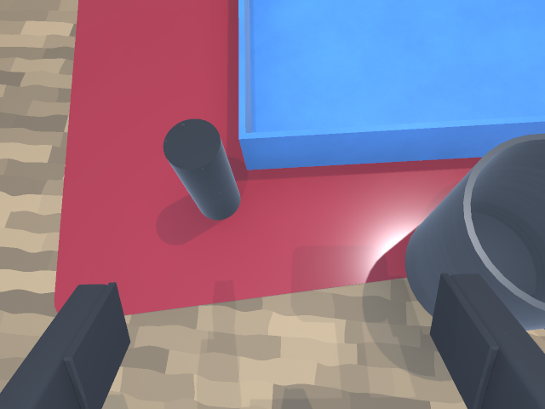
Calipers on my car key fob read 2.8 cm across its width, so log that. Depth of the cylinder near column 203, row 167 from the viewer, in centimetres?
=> 20.6 cm
